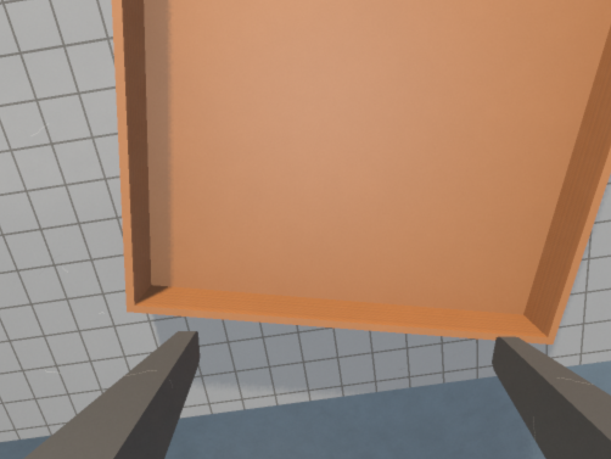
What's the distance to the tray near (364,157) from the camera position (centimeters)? 22.6 cm.
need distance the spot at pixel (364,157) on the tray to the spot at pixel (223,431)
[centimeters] 106.9 cm.
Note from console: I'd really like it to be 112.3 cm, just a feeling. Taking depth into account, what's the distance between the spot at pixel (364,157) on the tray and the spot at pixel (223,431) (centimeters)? 106.9 cm.
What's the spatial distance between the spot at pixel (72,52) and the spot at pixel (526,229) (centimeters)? 28.1 cm.
